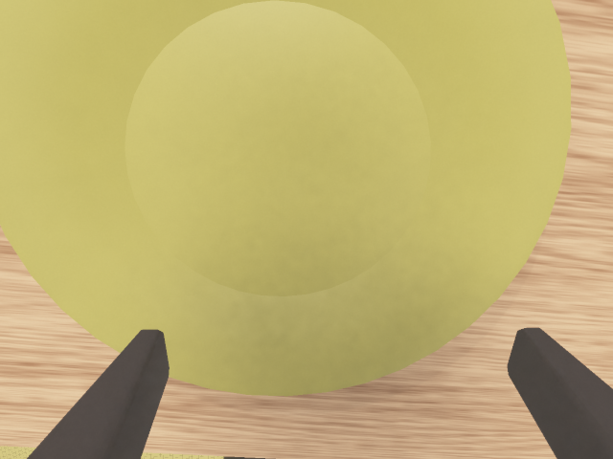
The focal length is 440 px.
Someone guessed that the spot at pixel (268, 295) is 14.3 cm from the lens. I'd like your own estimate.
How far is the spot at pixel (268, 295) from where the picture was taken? 19.9 cm
